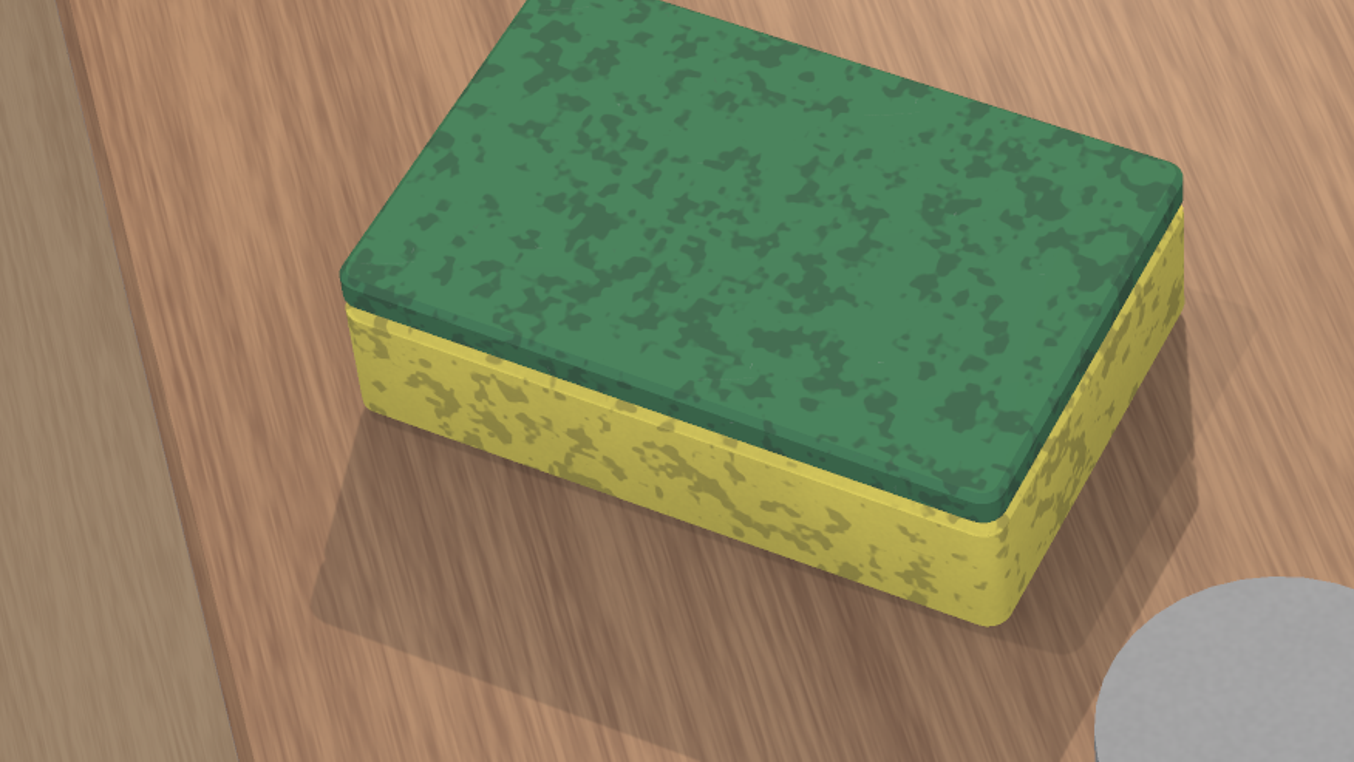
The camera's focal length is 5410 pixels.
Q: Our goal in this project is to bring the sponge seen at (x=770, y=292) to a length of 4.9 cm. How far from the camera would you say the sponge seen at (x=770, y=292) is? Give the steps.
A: True span ≈ 10.4 cm
Edge pixels: (414, 161), (1124, 411)
Apparent span = √((1124 − 414)² + (411 − 161)²) = 753 px
Distance = focal length × true span ÷ apparent span = 5410 × 10.4 ÷ 753 = 74.7 cm
